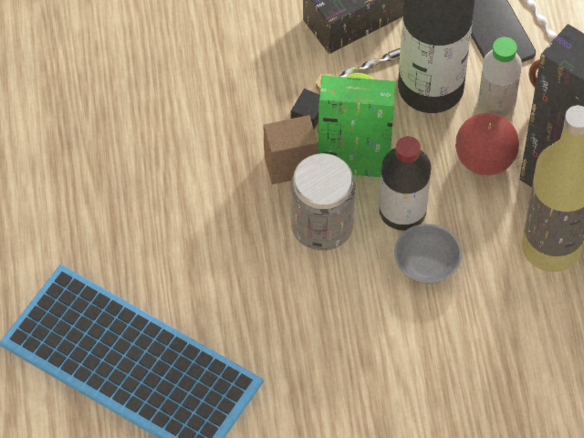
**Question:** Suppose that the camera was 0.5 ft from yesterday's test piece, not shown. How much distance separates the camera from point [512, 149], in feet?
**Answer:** Along the camera's viewing axis, point [512, 149] is 9.1 ft out.

